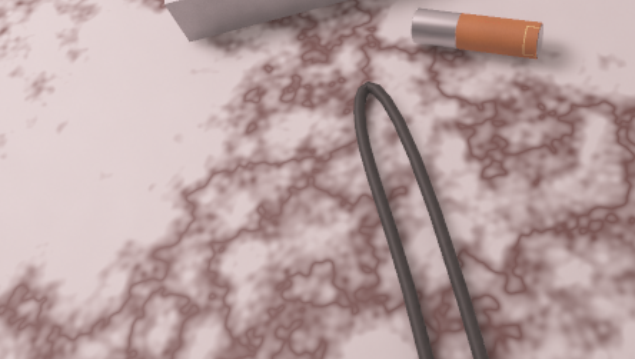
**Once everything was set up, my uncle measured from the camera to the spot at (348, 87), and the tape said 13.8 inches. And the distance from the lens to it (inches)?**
13.8

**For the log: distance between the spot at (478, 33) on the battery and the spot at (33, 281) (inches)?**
9.5

